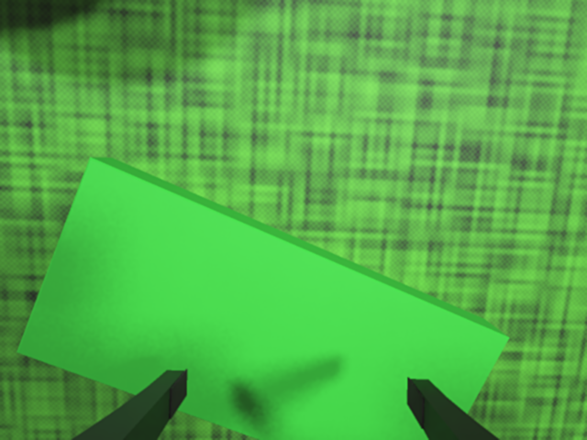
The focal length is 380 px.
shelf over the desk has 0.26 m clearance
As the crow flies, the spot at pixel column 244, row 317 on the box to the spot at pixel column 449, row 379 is 0.1 m.
